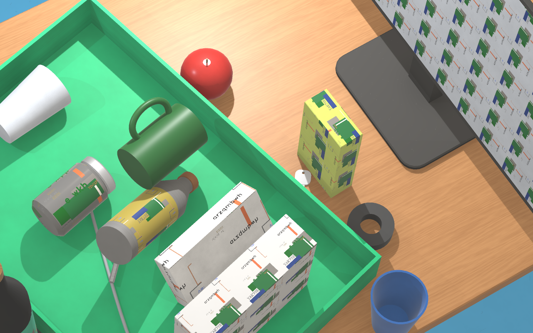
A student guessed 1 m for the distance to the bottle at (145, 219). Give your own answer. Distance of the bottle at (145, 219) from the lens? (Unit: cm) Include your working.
Real span ~ 6.0 cm
Opposite edges: (135, 199), (163, 231)
Span in the image = sqrt((163 - 135)**2 + (231 - 199)**2) = 43 px
Focal length ~ 1610 px
Depth = focal length * real span / span in the image = 1610 * 6.0 / 43 = 224.7 cm
